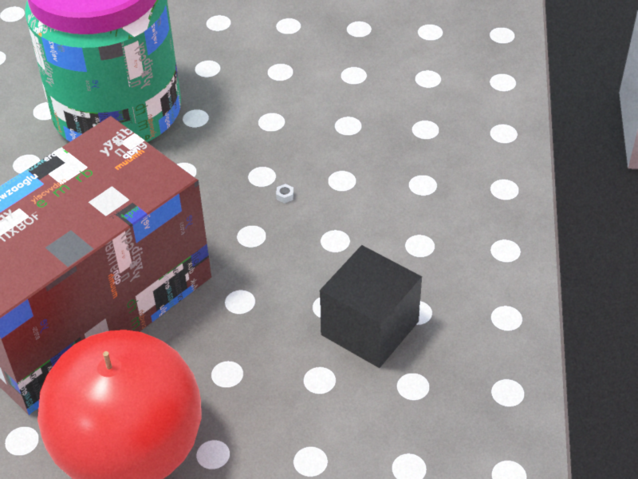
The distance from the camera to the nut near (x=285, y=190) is 27.2 inches.
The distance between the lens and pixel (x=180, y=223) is 23.6 inches.
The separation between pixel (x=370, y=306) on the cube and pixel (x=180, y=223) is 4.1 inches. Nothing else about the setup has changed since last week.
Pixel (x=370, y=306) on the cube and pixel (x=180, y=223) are 4.1 inches apart.
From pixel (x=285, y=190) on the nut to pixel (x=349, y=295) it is 4.6 inches.
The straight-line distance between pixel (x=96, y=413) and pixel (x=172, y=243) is 4.6 inches.
